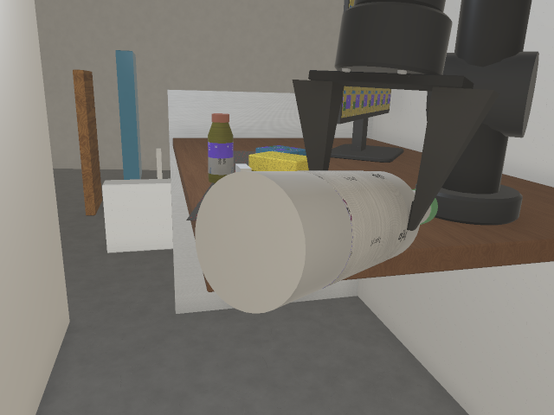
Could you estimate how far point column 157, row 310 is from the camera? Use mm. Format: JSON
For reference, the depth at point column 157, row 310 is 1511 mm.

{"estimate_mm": 1511}

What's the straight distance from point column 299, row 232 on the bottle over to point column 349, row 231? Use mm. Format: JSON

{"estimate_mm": 38}

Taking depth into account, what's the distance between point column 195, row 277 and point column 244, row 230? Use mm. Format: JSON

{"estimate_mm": 1341}

